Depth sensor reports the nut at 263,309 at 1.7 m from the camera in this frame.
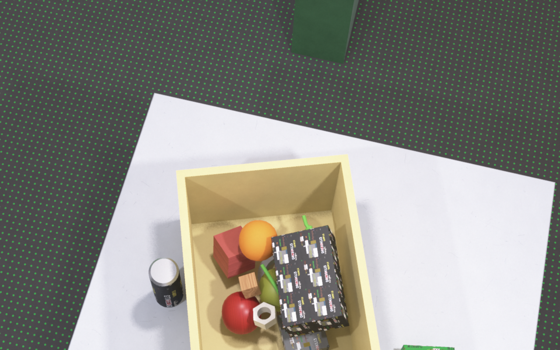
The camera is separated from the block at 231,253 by 1.73 m.
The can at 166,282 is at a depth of 1.66 m.
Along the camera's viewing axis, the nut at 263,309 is 1.7 m out.
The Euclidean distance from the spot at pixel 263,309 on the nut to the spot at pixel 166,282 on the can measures 0.18 m.
